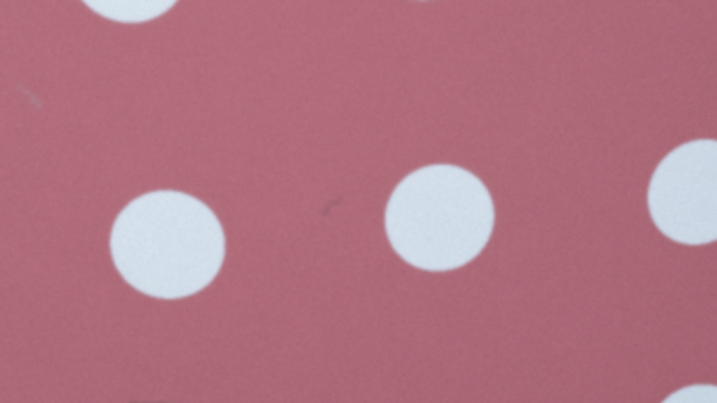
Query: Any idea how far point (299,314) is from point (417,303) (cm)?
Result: Estimated: 1.8 cm.
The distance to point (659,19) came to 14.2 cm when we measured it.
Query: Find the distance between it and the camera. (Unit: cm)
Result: Based on your figure, 14.2 cm.
